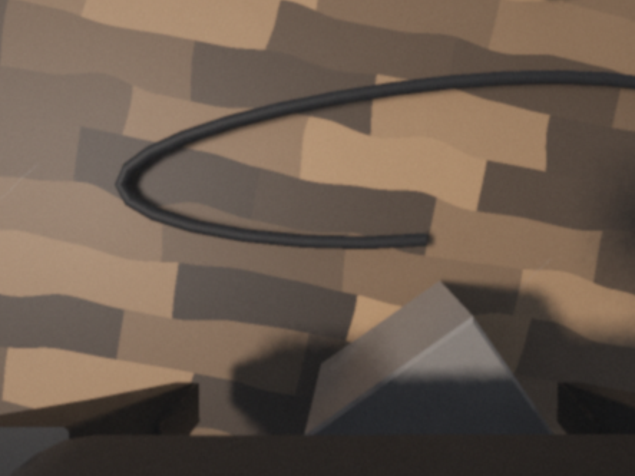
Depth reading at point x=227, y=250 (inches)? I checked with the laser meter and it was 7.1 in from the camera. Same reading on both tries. The camera is 7.1 in from point x=227, y=250.
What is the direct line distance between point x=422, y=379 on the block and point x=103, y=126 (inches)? Straight line: 5.6 in.
